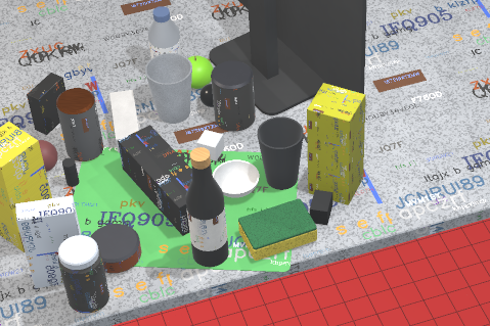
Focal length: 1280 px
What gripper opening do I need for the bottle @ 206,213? 0.06 m
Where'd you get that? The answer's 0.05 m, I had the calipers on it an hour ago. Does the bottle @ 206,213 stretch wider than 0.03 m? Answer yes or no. yes
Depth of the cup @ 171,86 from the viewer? 1.95 m
